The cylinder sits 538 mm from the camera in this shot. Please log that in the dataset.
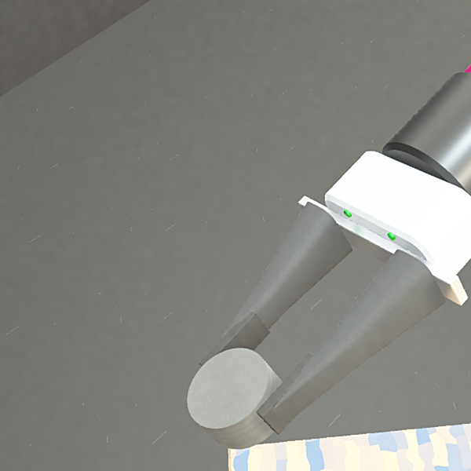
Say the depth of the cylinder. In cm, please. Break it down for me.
Depth ≈ 53.8 cm (given)
There's nothing to calculate: the depth is 53.8 cm.
